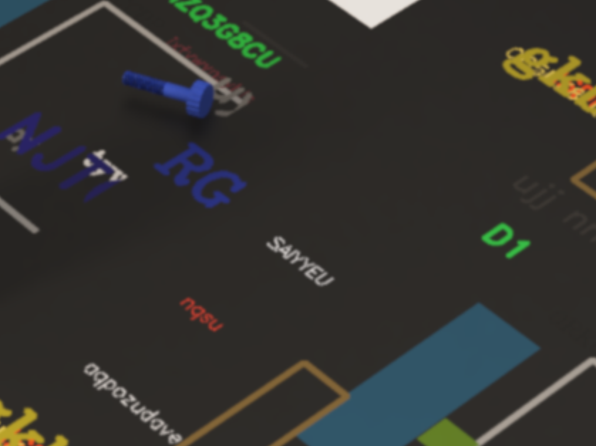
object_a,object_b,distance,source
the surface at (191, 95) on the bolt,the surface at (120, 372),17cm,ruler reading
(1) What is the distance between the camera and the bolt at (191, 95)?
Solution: 137.1cm.
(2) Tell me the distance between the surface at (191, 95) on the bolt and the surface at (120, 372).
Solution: No need to estimate: it's 17cm.
